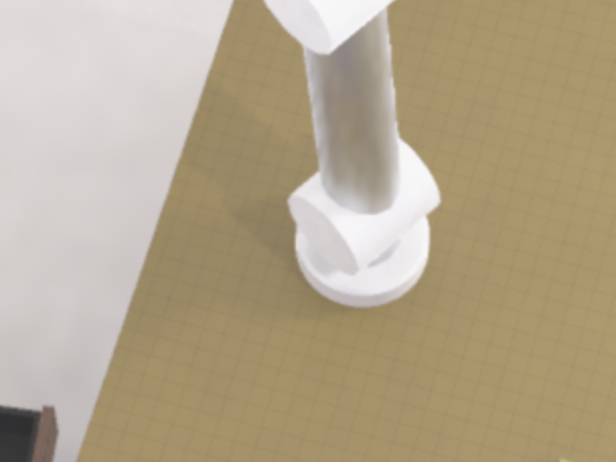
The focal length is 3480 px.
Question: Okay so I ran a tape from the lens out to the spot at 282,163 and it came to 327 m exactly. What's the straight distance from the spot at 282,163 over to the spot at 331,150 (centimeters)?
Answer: Estimated: 27 cm.

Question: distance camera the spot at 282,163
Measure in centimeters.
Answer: It looks closer to 327 cm, so I'd double-check that 327 m.

